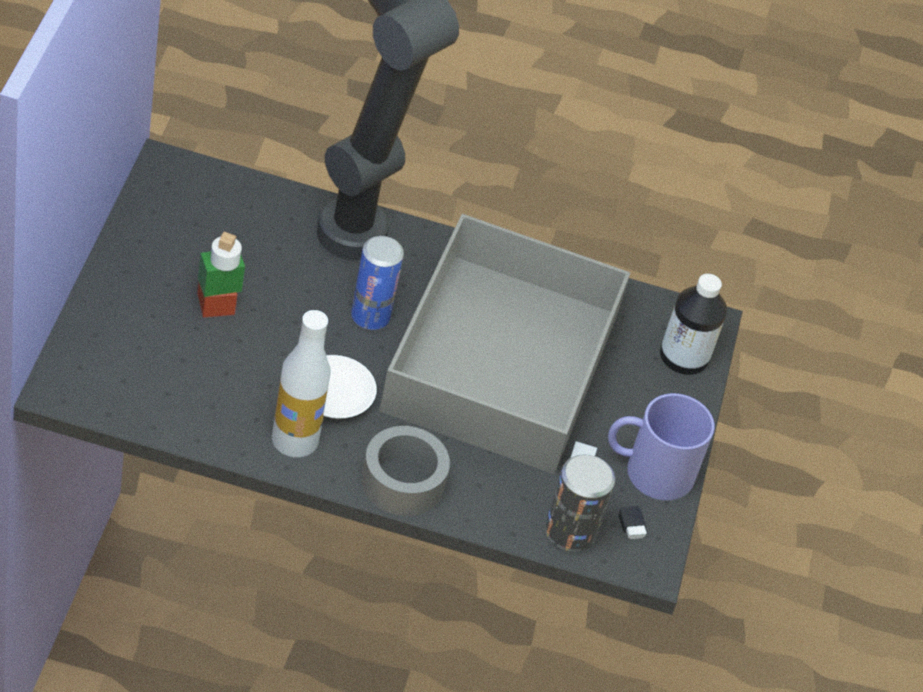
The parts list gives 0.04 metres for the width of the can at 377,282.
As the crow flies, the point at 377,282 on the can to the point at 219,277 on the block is 0.16 metres.
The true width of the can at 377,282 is 0.04 metres.
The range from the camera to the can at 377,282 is 2.38 metres.
